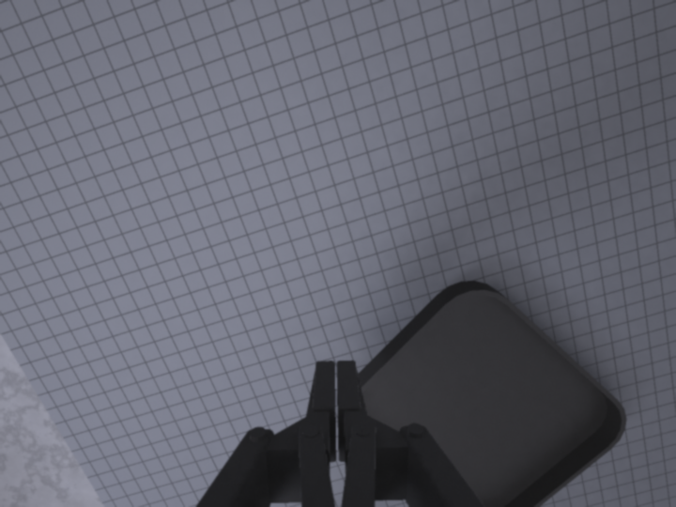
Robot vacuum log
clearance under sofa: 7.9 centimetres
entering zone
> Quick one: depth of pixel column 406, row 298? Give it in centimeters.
approximately 18.5 centimetres
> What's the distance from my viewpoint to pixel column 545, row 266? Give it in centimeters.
approximately 18.2 centimetres
